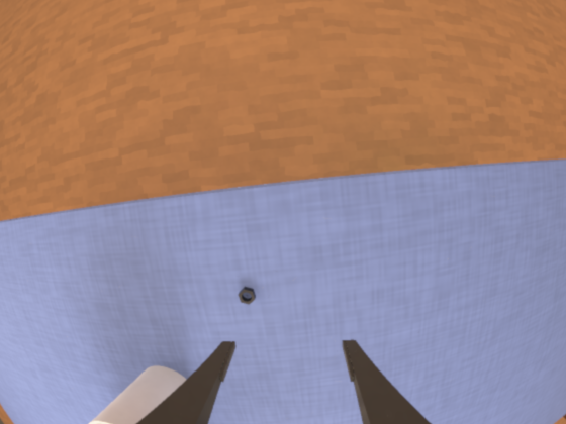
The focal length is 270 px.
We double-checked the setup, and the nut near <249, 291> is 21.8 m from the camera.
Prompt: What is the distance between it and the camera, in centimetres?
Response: I think there's been a mix-up: it looks like 21.8 cm, not 21.8 m.

